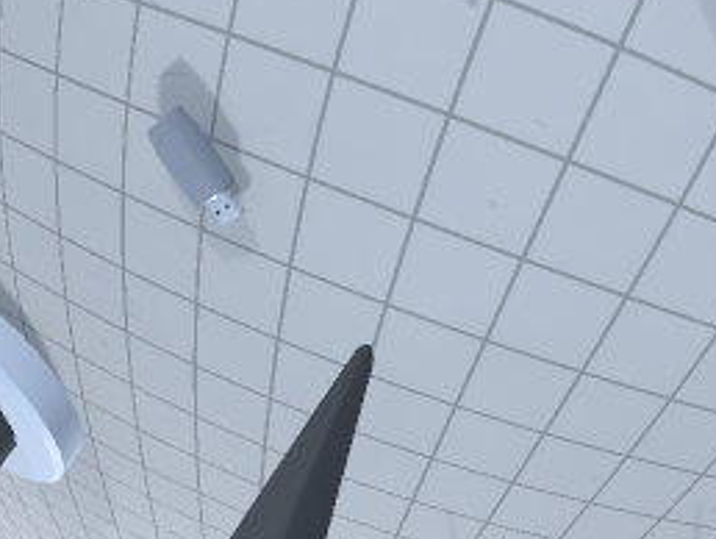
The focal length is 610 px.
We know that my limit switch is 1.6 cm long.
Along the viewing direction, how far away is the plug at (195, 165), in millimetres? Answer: 140 millimetres
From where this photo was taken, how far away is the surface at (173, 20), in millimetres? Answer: 131 millimetres
